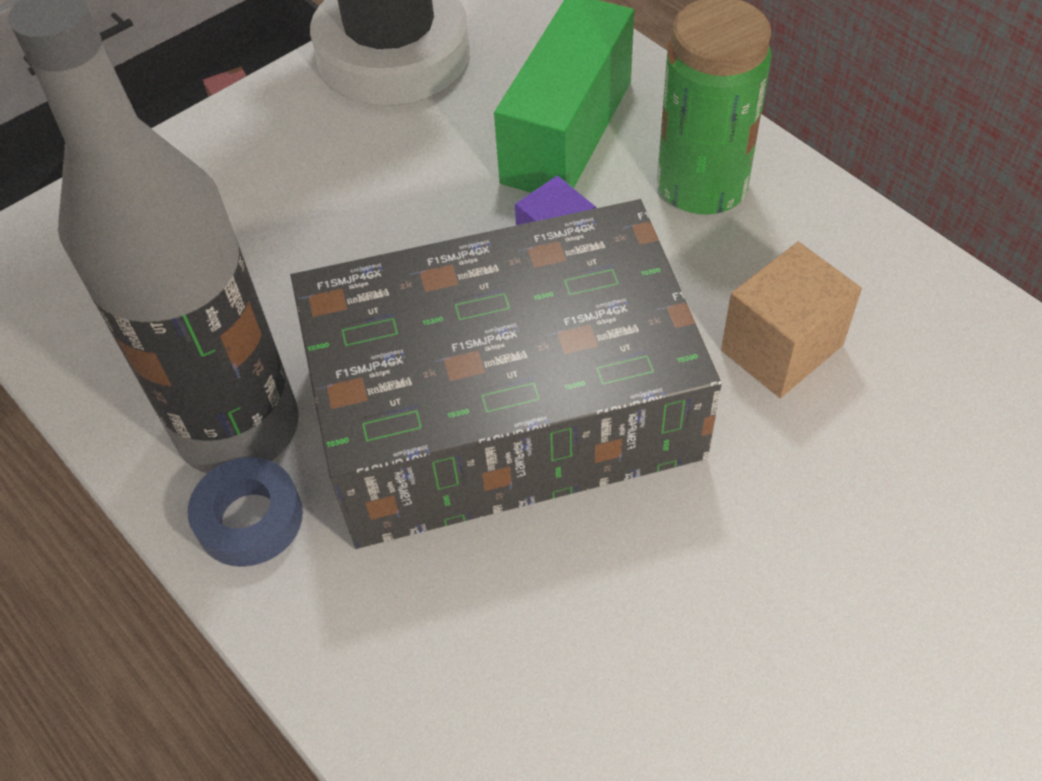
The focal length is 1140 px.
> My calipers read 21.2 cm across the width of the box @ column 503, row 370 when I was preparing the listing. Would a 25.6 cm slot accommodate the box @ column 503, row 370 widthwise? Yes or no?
Yes
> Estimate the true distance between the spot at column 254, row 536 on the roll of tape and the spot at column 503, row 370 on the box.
16.7 cm
